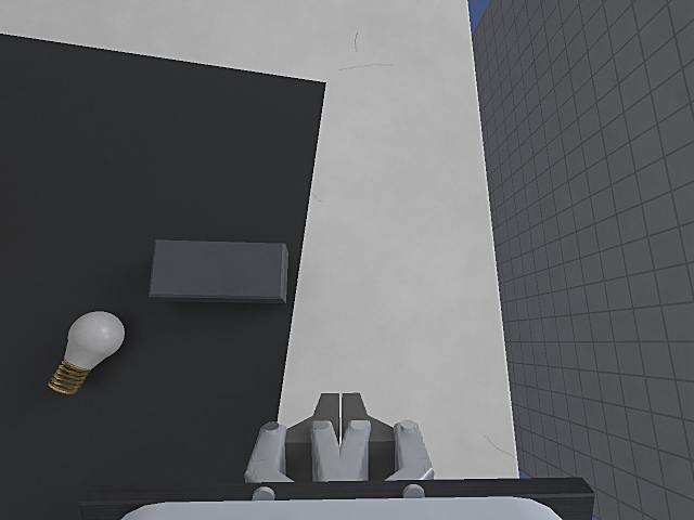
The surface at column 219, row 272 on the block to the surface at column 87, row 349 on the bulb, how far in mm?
Approximately 73 mm.
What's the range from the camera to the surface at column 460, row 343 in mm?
Approximately 229 mm.
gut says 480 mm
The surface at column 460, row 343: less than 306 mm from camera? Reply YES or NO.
YES.
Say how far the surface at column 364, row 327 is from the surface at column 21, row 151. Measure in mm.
Approximately 229 mm.
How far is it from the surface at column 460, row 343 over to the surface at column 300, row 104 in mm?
Approximately 179 mm.
